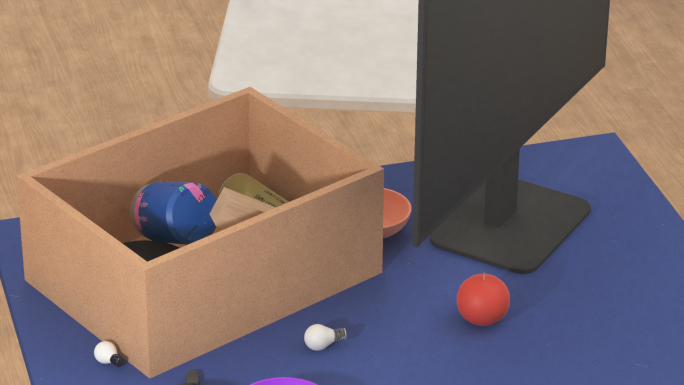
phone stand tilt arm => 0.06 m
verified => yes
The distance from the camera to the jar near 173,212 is 3.11 m.
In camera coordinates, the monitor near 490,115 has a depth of 3.13 m.
